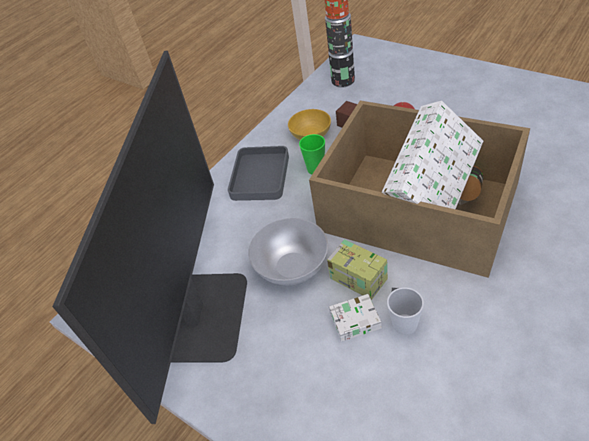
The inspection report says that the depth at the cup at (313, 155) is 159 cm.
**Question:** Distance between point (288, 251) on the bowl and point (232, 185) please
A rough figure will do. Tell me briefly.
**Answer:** Point (288, 251) on the bowl and point (232, 185) are 32 cm apart.

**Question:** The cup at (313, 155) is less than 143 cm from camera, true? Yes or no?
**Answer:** no

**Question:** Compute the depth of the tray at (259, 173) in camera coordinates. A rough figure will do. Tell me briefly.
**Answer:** The distance from the camera to the tray at (259, 173) is 170 cm.

